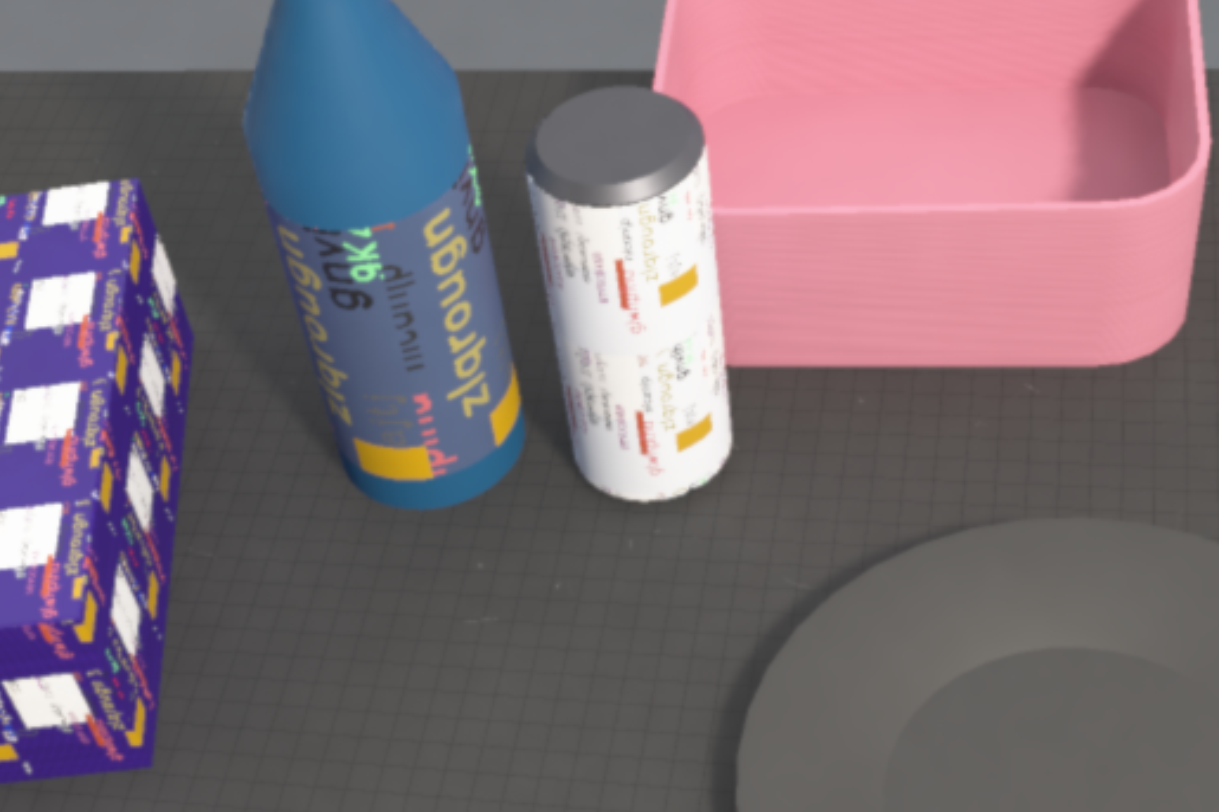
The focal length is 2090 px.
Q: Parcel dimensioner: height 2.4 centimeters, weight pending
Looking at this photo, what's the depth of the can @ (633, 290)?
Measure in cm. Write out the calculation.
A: Physical size ≈ 5.0 cm
Opposite edges: (550, 304), (714, 284)
Apparent size = √((714 - 550)² + (304 - 284)²) = 165 px
Depth = focal length × physical size / apparent size = 2090 × 5.0 / 165 = 63.3 cm
